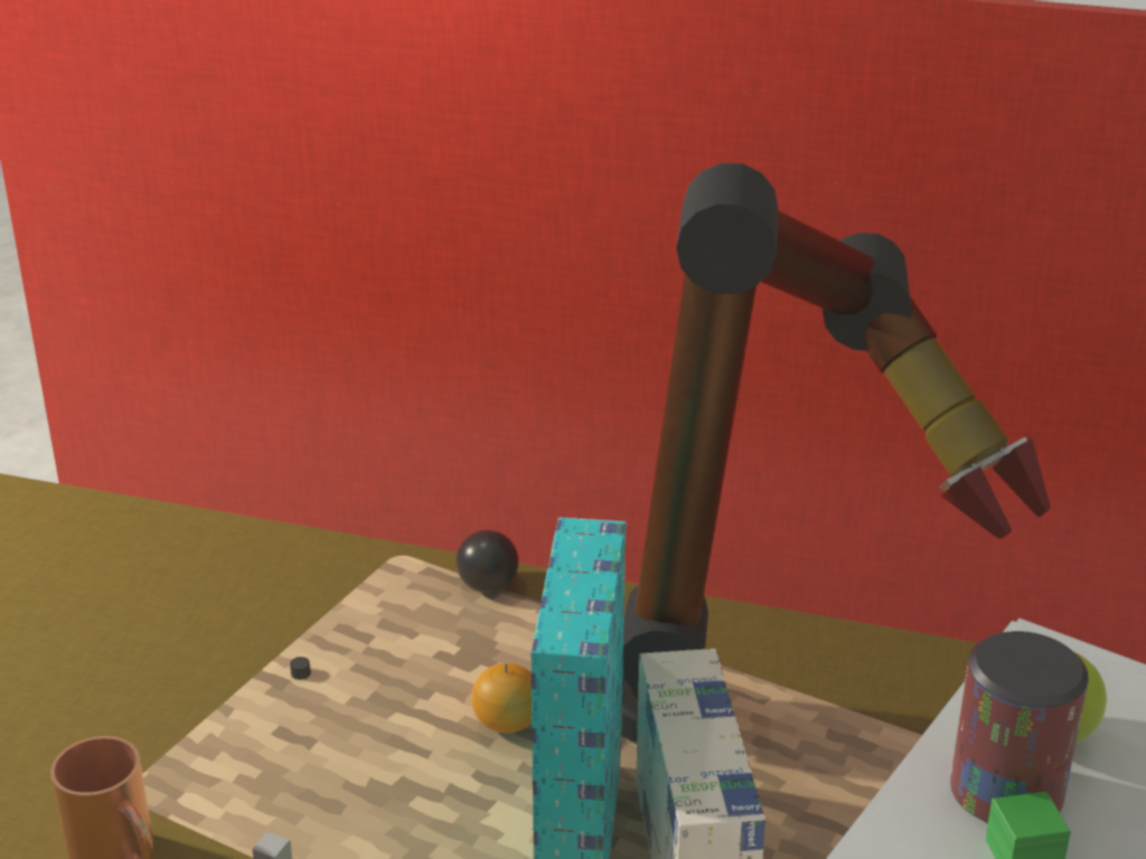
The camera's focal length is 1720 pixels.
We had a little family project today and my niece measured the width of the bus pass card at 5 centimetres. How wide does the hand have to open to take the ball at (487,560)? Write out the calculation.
Distance: about 178.9 cm
Opposite edges: (456, 561), (518, 561)
Size in pixels = 518 - 456 = 62 px
Real size = distance * size in pixels / focal length = 178.9 * 62 / 1720 = 6.4 cm
